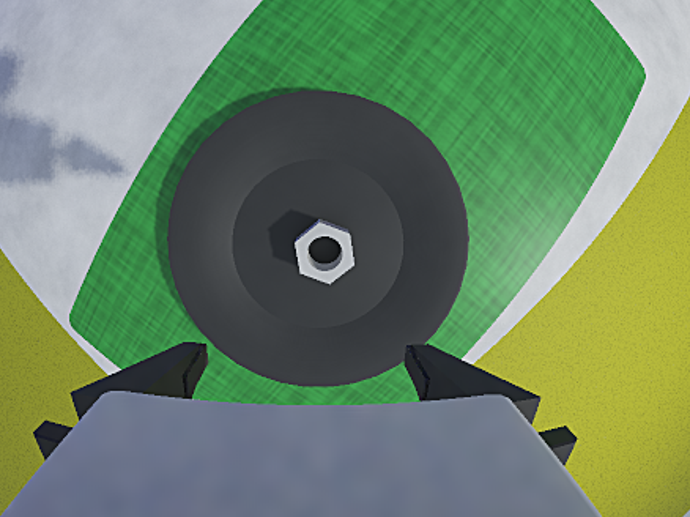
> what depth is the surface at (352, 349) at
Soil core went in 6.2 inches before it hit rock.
Around 11 inches.
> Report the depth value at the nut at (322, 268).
Around 10.1 inches.
